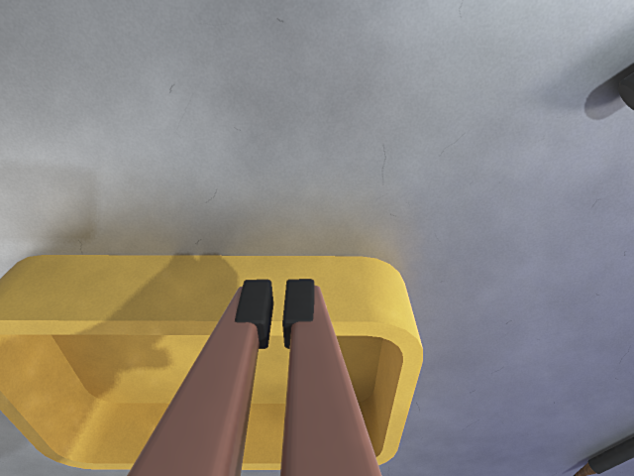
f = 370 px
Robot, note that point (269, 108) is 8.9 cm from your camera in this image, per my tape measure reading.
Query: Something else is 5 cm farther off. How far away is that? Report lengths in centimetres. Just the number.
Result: 13.9
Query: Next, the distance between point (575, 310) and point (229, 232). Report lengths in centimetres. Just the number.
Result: 12.1
